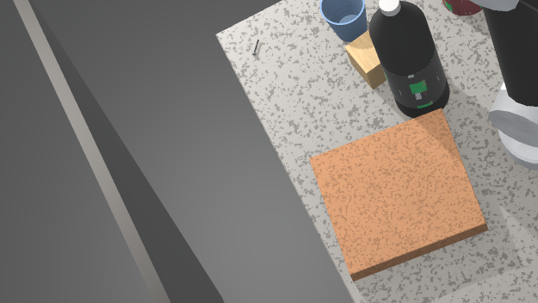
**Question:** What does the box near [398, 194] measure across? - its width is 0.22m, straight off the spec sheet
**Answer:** 0.22m

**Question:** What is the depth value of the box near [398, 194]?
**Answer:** 3.71m

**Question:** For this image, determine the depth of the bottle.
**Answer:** 3.61m

